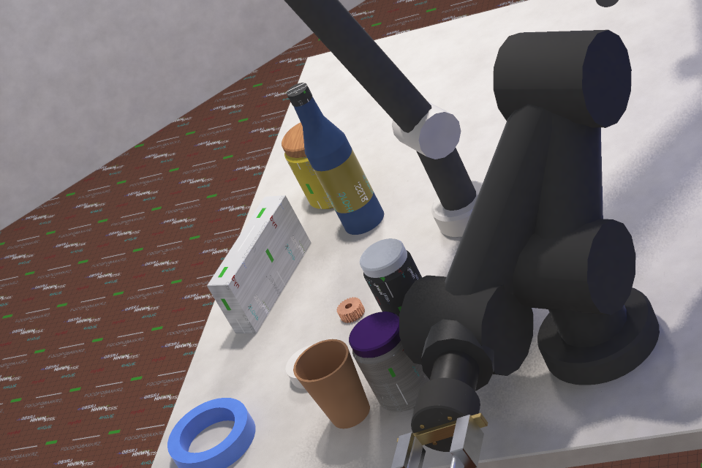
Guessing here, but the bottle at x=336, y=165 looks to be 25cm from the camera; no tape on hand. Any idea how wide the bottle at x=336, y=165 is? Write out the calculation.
Distance ≈ 221.9 cm
Edges: (312, 167), (351, 148)
Size in pixels = √((351 - 312)² + (167 - 148)²) = 43 px
Focal length ≈ 1640 px
Real size = distance × size in pixels / focal length = 221.9 × 43 / 1640 = 5.8 cm
